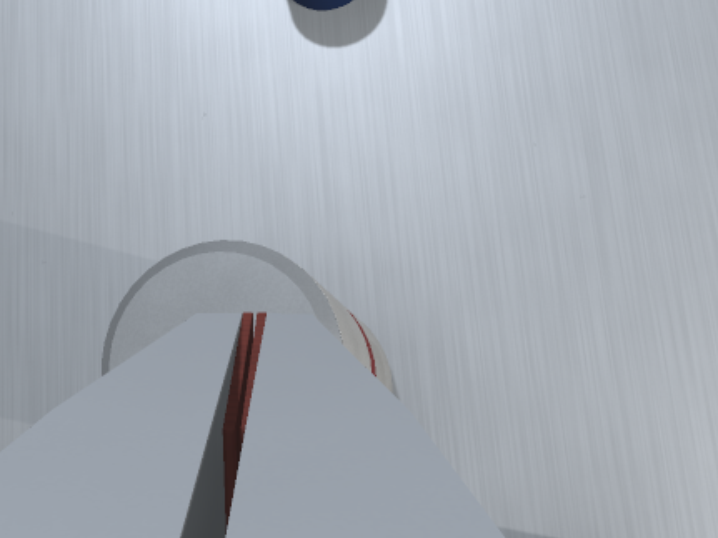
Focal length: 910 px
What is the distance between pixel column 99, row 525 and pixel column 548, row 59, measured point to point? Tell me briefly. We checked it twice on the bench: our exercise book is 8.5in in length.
About 12.4in apart.
